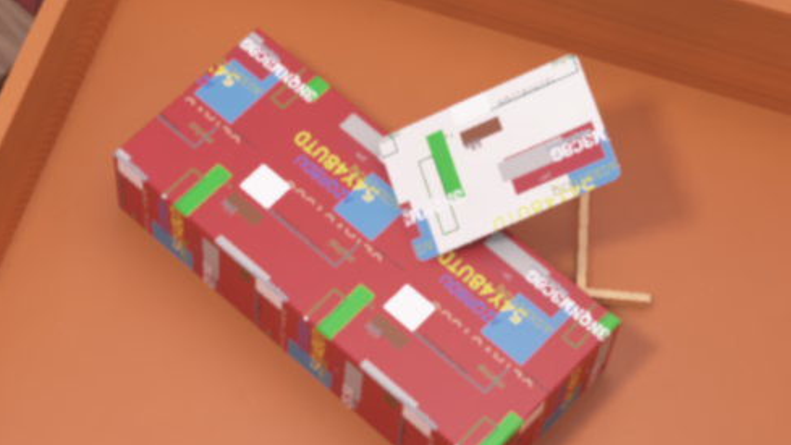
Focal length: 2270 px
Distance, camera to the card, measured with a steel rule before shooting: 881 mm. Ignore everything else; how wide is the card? 52 mm
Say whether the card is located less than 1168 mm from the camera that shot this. yes
